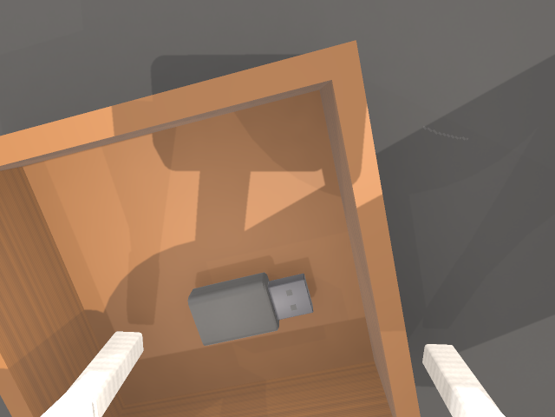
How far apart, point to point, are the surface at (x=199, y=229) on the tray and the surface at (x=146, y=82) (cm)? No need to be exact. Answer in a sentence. Measured point to point, the surface at (x=199, y=229) on the tray and the surface at (x=146, y=82) are 5 cm apart.
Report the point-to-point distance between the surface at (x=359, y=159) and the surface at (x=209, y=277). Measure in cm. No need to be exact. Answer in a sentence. A string stretched from the surface at (x=359, y=159) to the surface at (x=209, y=277) would measure 7 cm.
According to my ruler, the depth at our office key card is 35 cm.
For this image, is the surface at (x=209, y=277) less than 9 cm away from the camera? nope
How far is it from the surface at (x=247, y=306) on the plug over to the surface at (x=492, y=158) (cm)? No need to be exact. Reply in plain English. Straight-line distance, the surface at (x=247, y=306) on the plug to the surface at (x=492, y=158): 9 cm.
